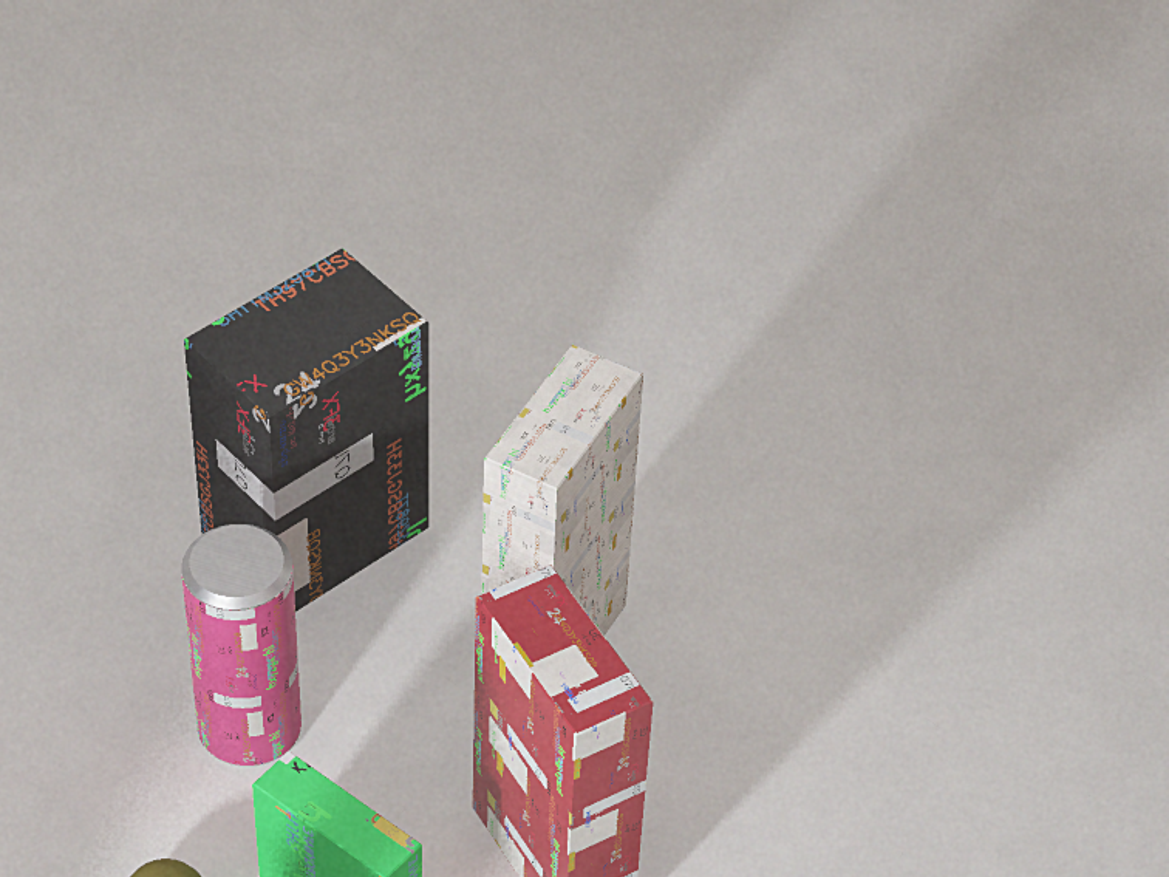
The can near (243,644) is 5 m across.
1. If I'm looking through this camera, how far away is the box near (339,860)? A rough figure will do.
142 centimetres
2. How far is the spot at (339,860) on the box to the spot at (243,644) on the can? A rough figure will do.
12 centimetres
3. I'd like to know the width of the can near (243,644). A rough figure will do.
5 m can't be right. It looks like about 5 centimetres.
